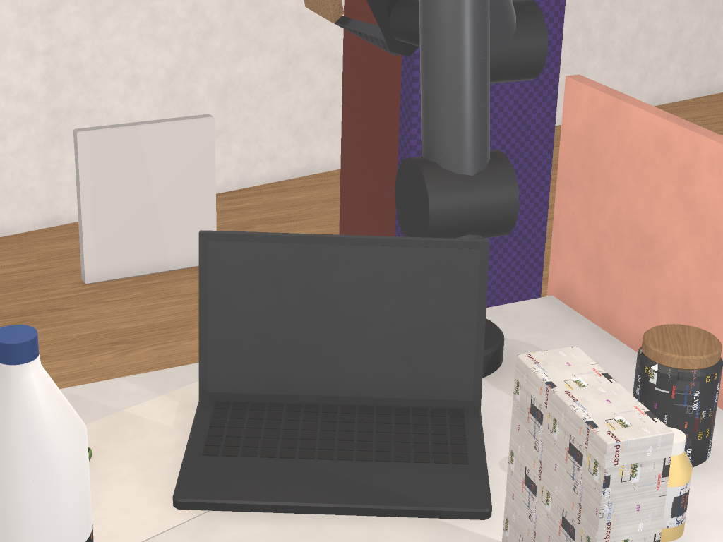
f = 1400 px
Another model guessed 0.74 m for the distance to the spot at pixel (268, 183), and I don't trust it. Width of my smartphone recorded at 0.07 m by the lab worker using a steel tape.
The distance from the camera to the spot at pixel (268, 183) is 4.79 m.
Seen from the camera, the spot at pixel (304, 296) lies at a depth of 1.46 m.
